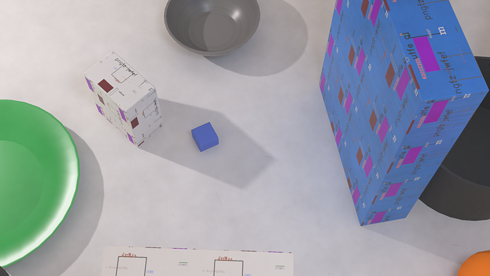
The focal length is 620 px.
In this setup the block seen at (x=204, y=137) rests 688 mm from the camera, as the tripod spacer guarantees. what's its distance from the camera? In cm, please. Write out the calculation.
Depth = 68.8 cm (your figure)
Answer: 68.8 cm
